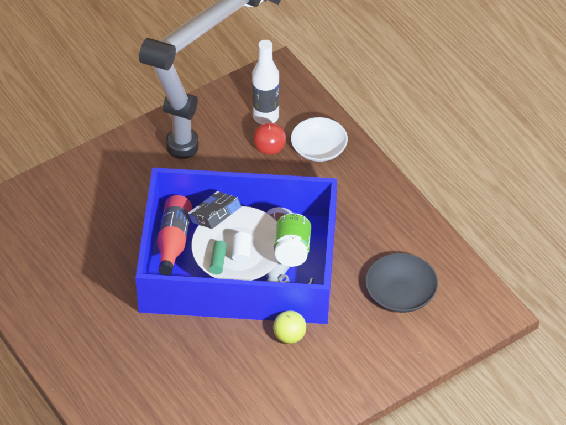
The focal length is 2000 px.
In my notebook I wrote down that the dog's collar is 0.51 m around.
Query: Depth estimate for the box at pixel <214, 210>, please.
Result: Roughly 4.25 m.
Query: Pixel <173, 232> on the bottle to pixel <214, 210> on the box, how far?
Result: I'd say 0.1 m.
